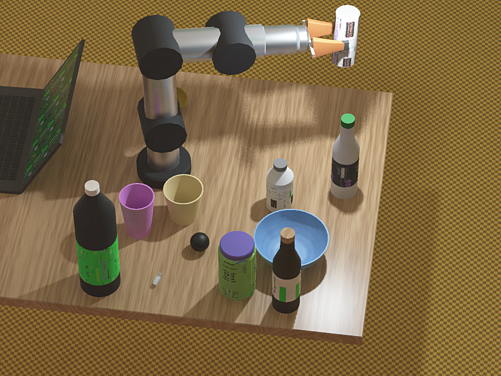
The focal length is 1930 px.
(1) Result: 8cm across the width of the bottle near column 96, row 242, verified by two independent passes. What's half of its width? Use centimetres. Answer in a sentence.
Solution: That would be 4cm.
